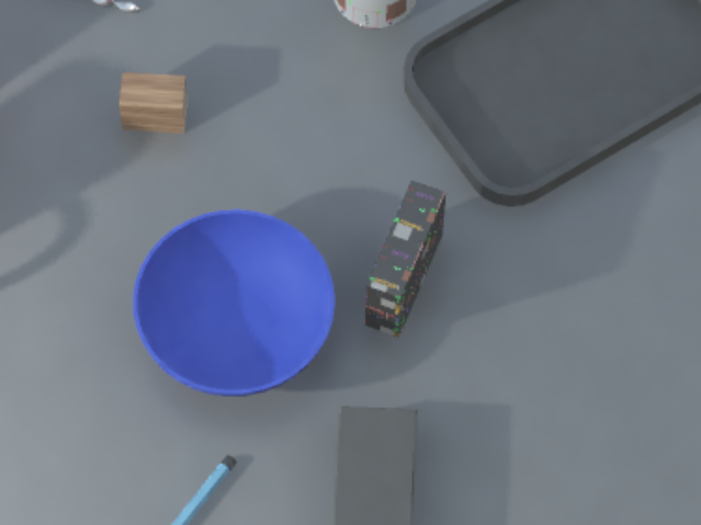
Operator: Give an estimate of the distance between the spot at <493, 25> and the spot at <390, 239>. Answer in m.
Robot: 0.24 m
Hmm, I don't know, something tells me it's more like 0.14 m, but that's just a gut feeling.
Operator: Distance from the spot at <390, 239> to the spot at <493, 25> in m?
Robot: 0.24 m
